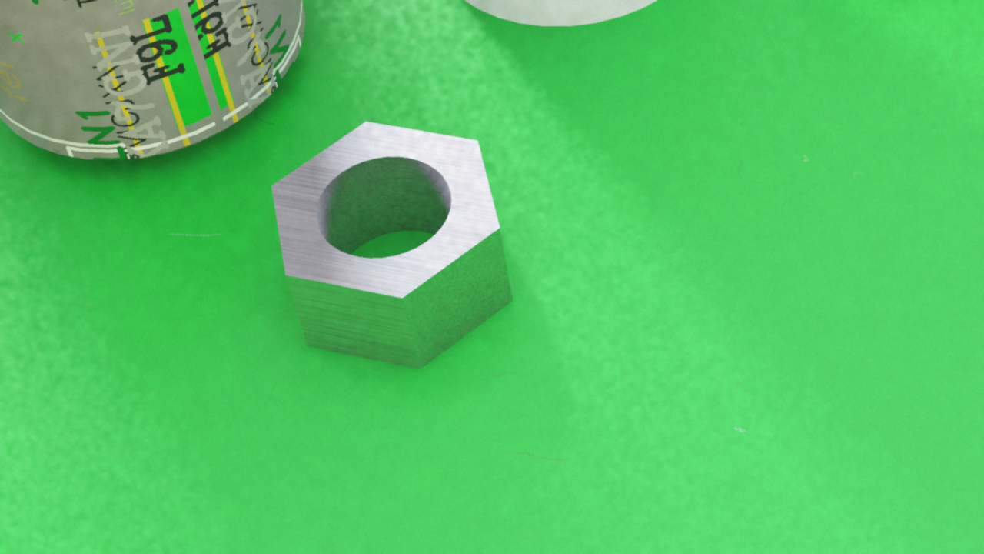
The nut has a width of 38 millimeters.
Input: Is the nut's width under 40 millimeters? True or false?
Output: True.
